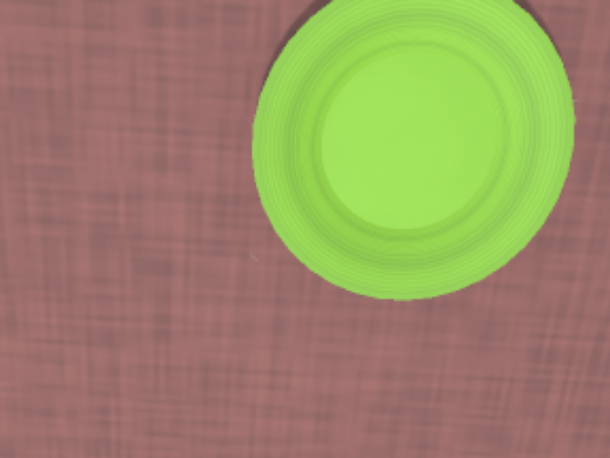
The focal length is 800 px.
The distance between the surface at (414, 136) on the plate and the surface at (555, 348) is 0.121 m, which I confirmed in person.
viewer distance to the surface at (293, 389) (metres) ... 0.365
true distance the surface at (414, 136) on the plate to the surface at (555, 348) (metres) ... 0.121
